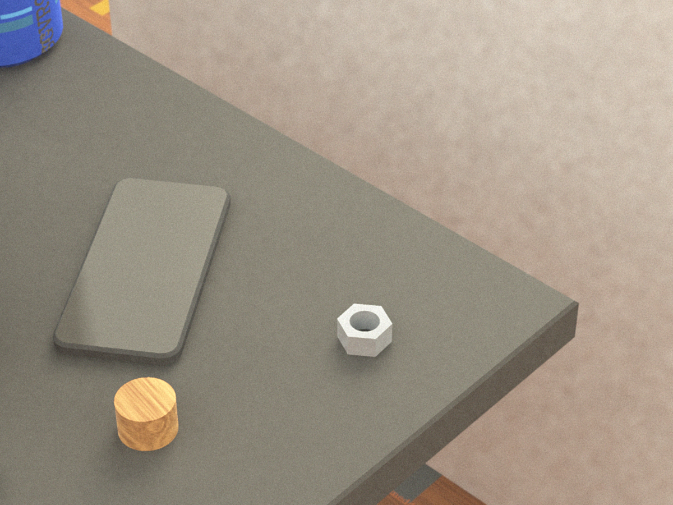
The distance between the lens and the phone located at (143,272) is 0.966 m.
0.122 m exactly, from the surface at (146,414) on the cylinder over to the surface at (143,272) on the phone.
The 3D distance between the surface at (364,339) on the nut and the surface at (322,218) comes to 0.117 m.
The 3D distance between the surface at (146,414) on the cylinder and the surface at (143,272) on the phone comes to 0.122 m.
